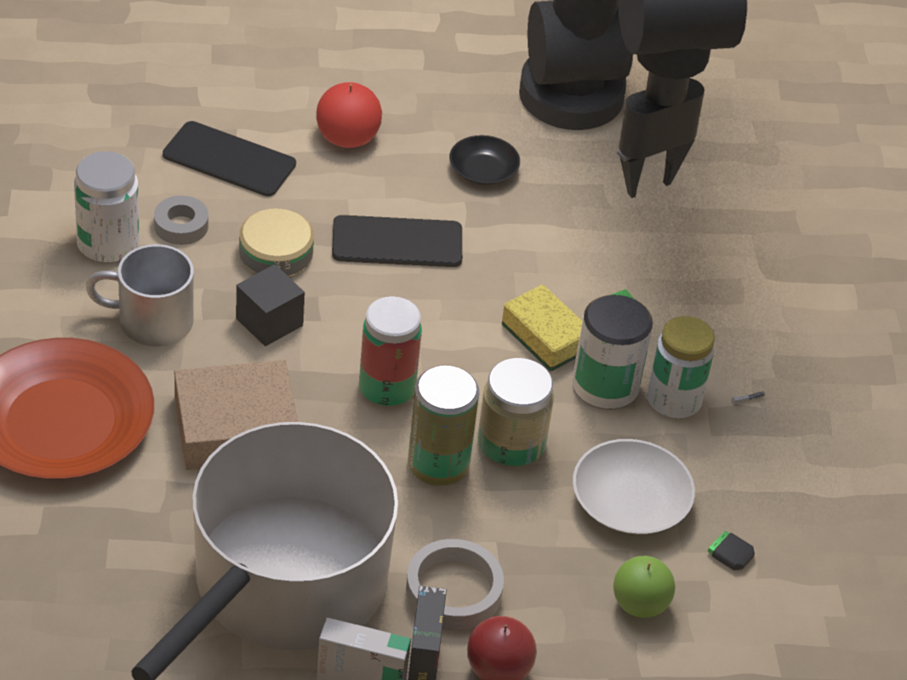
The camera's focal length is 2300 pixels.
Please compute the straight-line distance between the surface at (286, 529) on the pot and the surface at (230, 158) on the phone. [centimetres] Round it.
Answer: 56 cm
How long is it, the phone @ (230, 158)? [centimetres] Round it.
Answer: 15 cm
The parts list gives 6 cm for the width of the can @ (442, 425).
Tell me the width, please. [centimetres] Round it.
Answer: 6 cm
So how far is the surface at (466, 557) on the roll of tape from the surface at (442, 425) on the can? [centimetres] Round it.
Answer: 12 cm
